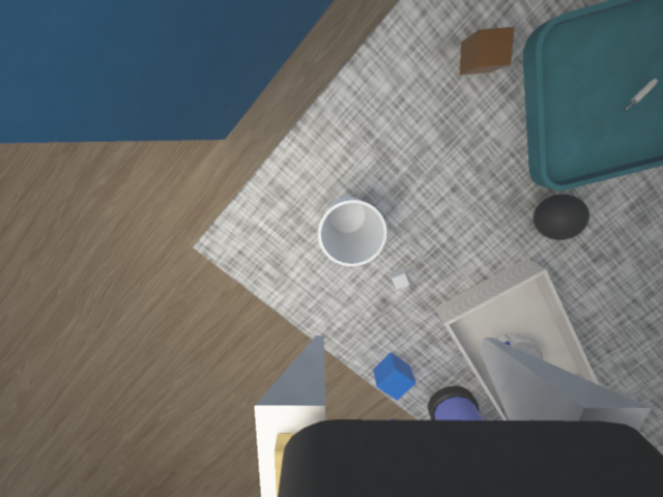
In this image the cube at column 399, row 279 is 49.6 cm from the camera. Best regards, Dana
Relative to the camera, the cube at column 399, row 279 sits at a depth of 49.6 cm.
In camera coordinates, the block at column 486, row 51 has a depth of 37.2 cm.
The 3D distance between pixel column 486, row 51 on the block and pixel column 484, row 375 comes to 51.4 cm.
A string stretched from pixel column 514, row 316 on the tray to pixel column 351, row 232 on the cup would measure 31.6 cm.
